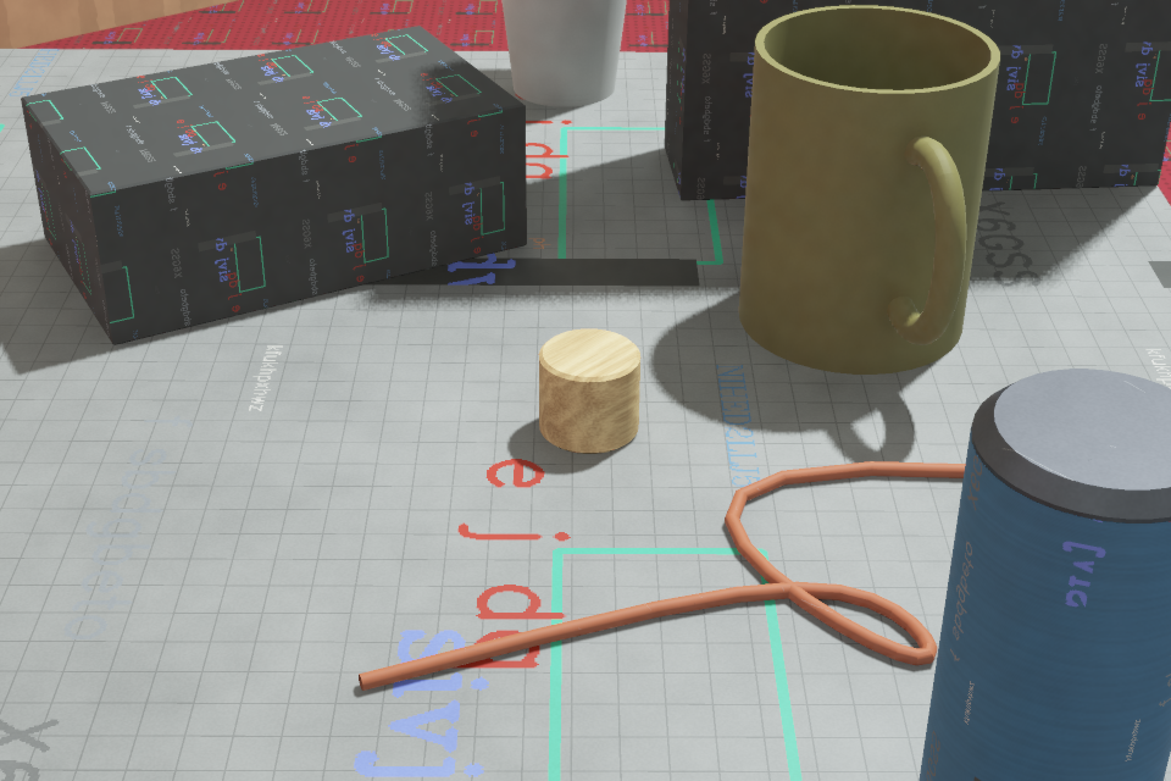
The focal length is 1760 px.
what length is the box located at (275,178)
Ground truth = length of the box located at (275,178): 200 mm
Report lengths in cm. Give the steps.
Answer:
True size = 20.0 cm (given)
There's nothing to calculate: the length is 20.0 cm.
